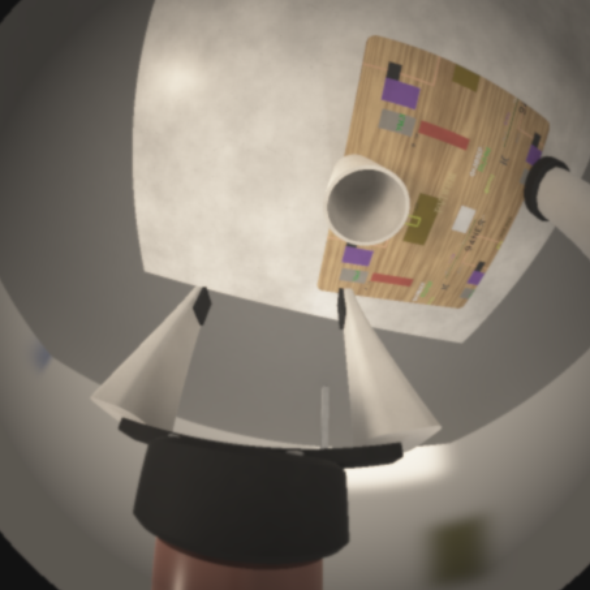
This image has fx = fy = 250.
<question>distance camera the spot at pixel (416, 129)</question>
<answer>0.187 meters.</answer>
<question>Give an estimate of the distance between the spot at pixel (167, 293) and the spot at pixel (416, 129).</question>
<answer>1.65 meters.</answer>
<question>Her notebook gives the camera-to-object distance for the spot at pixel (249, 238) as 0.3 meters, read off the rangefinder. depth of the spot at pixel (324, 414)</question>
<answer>1.942 meters.</answer>
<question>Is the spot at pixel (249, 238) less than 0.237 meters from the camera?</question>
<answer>Nope.</answer>
